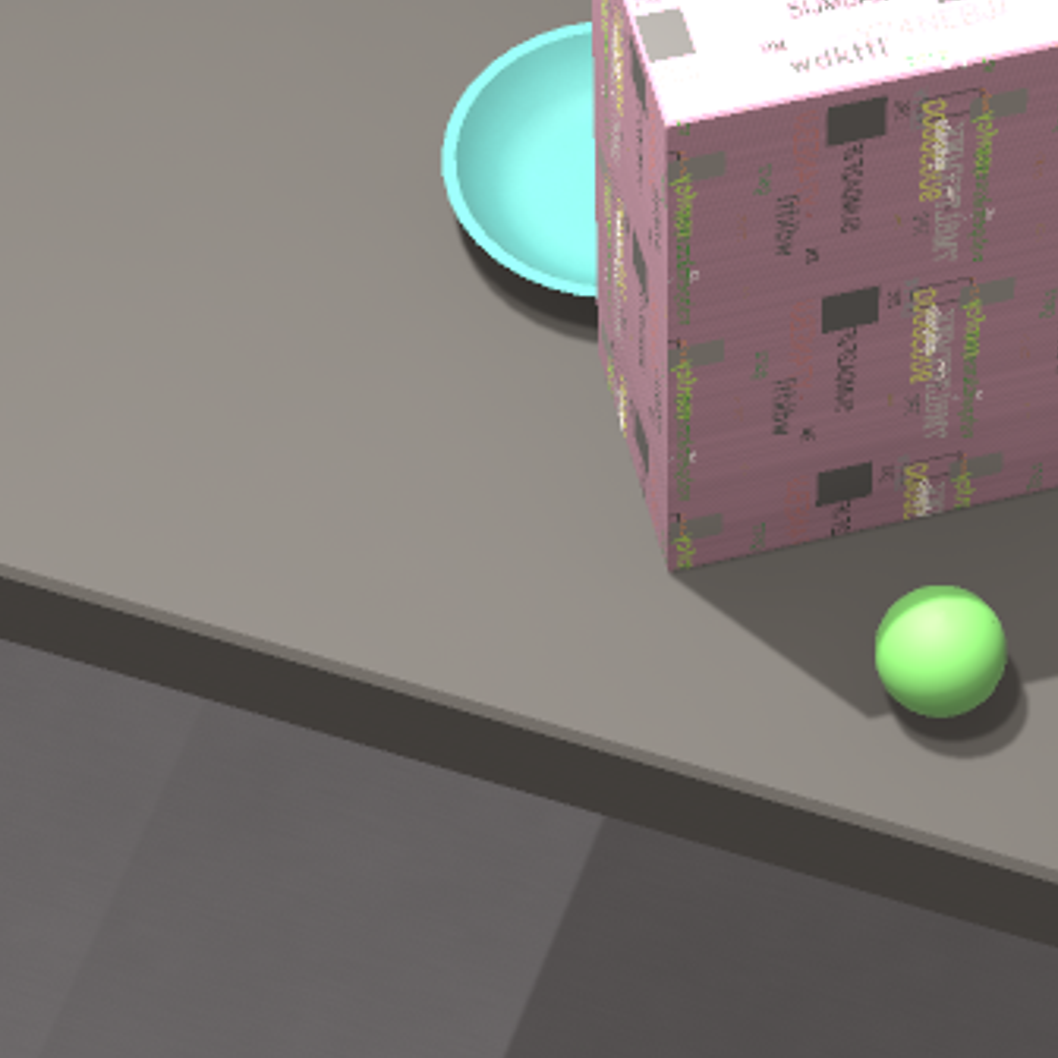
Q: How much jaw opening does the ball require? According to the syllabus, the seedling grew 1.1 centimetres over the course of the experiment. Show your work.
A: Depth ≈ 139.4 cm
Opposite edges: (876, 651), (1006, 651)
Size in the image = 1006 - 876 = 130 px
Focal length ≈ 6480 px
Physical size = depth · size in the image / focal length = 139.4 · 130 / 6480 = 2.8 cm
